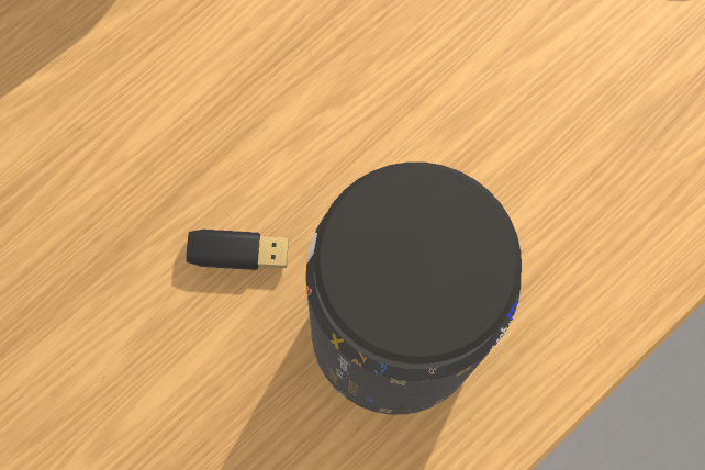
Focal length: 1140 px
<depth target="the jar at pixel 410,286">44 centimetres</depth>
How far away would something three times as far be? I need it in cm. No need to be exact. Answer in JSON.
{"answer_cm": 132}
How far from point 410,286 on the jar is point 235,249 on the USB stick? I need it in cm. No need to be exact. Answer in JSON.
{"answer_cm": 18}
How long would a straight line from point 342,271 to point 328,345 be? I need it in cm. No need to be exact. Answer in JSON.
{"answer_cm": 5}
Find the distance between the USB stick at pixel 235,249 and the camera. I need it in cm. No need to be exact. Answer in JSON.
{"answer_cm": 60}
